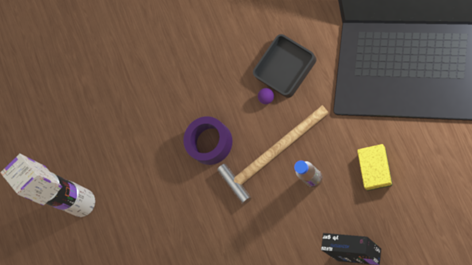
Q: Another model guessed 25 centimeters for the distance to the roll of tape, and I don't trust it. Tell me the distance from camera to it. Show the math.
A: True span: about 12.0 cm
Opposite edges: (188, 127), (227, 153)
Span in pixels = sqrt((227 - 188)^2 + (153 - 127)^2) = 47 px
Focal length: about 1160 px
Depth = focal length * true span / span in pixels = 1160 * 12.0 / 47 = 296.2 cm
